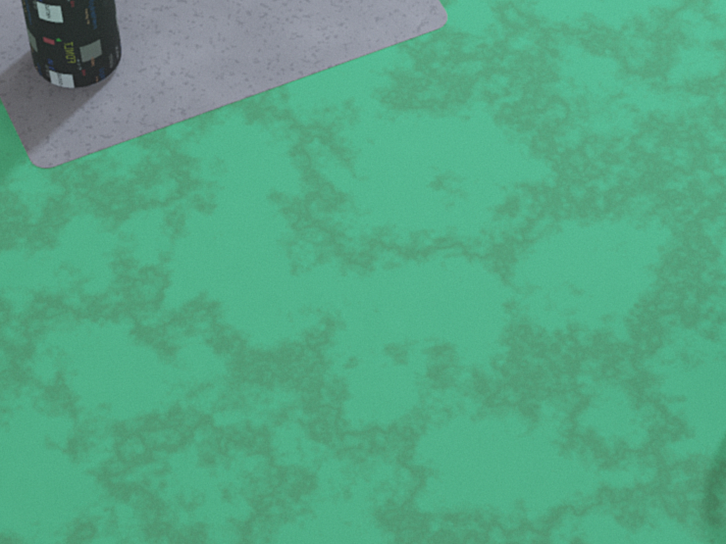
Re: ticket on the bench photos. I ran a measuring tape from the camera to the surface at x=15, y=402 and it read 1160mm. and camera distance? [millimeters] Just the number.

1160

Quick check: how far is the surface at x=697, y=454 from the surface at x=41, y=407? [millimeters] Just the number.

349

